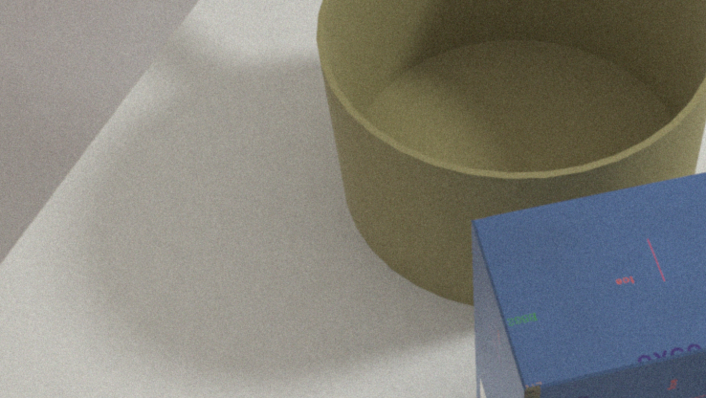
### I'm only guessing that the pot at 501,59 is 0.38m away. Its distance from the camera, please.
0.696m

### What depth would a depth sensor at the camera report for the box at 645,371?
0.404m

